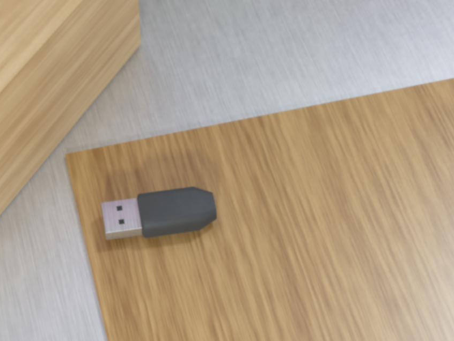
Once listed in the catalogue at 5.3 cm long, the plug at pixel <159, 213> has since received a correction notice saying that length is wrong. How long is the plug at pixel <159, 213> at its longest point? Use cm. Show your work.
Depth: about 35.4 cm
Edges: (103, 221), (215, 205)
Span in pixels = sqrt((215 - 103)^2 + (221 - 205)^2) = 113 px
Focal length: about 1100 px
Physical span = depth * span in pixels / focal length = 35.4 * 113 / 1100 = 3.6 cm
